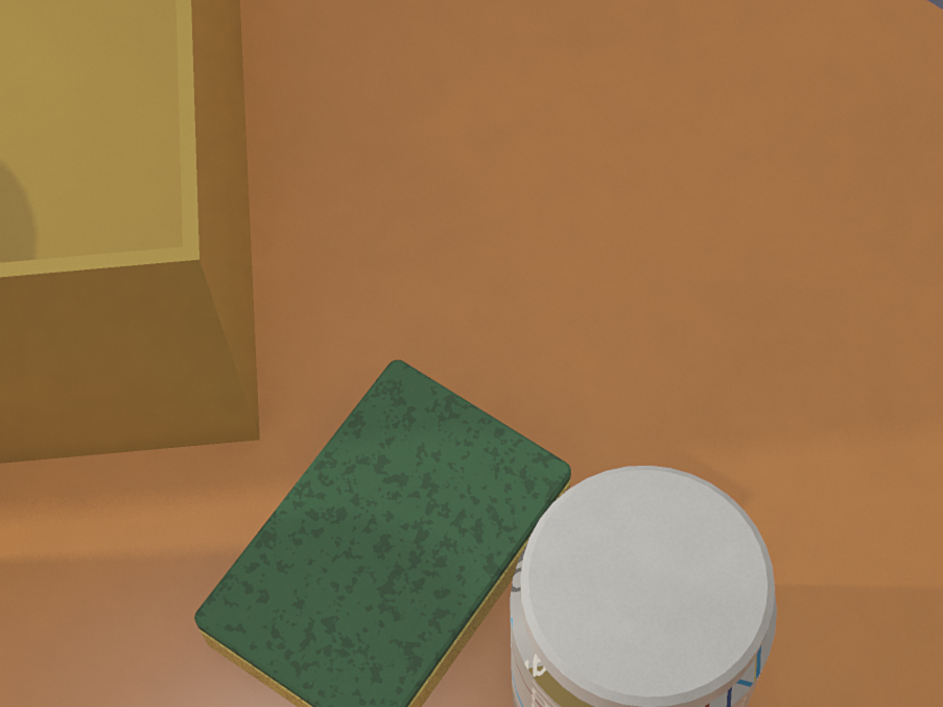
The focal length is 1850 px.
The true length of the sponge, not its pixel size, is 10.5 cm.
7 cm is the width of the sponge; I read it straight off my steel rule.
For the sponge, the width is 7 cm.
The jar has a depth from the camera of 45.6 cm.
